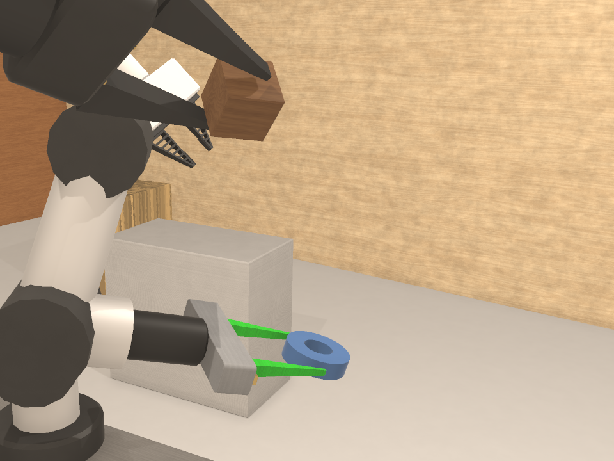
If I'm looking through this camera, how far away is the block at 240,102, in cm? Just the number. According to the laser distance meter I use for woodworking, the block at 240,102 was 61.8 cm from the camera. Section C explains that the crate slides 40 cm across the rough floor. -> 61.8
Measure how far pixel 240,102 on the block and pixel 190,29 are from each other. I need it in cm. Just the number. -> 8.8
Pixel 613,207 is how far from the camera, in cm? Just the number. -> 398.9
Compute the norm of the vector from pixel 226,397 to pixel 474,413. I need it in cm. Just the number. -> 111.2
